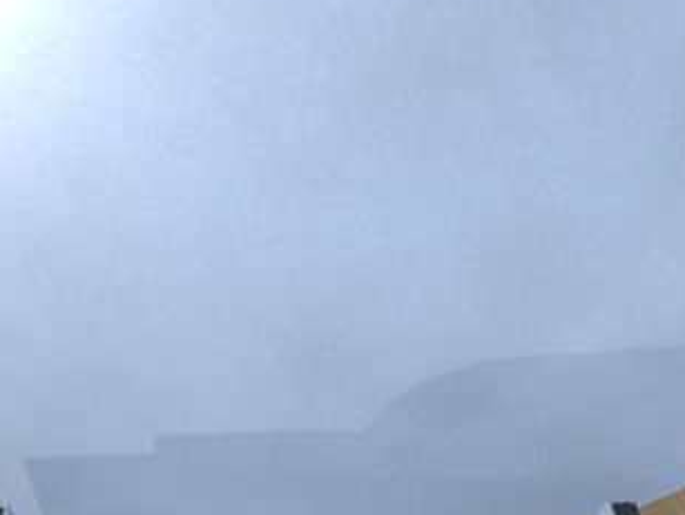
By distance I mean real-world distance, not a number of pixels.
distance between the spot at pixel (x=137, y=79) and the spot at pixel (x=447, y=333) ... 5.2 cm
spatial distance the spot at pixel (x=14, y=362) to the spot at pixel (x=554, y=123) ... 7.7 cm
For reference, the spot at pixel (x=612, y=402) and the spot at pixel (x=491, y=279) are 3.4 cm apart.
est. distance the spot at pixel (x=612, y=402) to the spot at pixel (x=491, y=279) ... 3.4 cm
